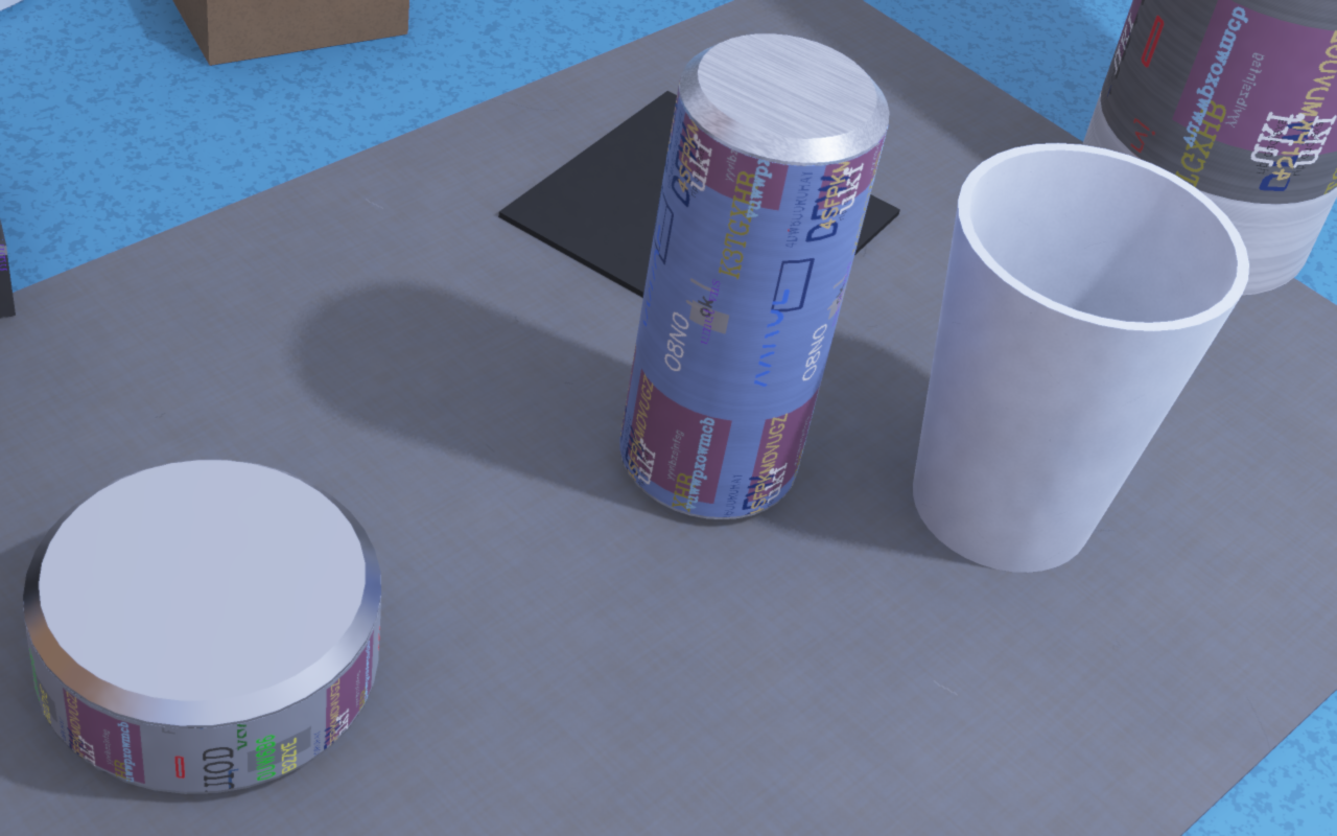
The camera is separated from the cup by 48.3 cm.
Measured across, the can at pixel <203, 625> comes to 8.2 cm.
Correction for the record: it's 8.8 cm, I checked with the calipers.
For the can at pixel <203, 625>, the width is 8.8 cm.
